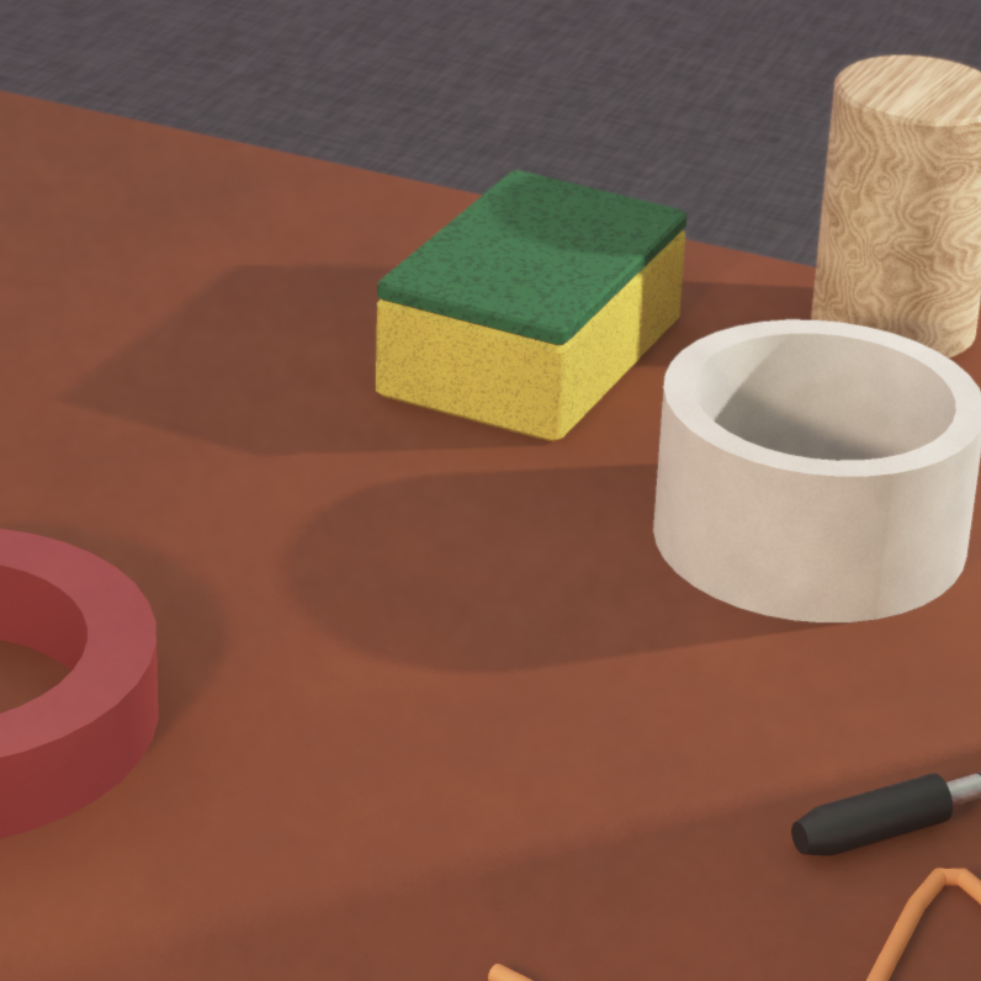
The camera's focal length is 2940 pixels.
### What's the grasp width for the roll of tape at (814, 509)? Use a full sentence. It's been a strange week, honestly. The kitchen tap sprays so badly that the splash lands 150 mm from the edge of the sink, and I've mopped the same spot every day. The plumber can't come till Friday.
For the roll of tape at (814, 509), the width is 90 mm.

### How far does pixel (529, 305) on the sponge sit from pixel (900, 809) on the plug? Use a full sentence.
The distance from pixel (900, 809) on the plug to pixel (529, 305) on the sponge is 234 mm.

